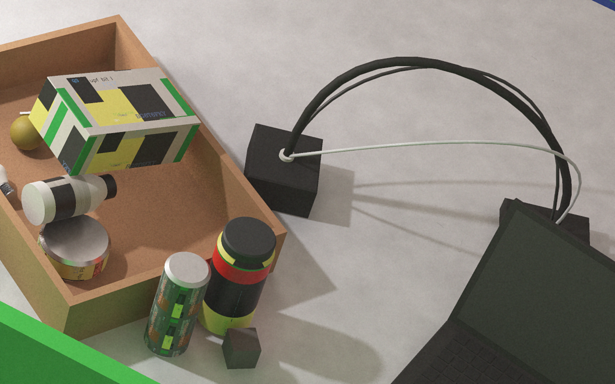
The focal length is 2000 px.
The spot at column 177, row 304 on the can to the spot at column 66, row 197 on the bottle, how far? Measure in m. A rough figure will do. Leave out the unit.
0.2
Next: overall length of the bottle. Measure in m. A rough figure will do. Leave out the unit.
0.1
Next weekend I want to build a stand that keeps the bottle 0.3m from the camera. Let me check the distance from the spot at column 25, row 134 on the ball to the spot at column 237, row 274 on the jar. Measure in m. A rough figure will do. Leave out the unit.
0.4
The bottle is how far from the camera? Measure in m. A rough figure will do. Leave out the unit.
2.3
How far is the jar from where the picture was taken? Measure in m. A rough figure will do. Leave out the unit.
2.3
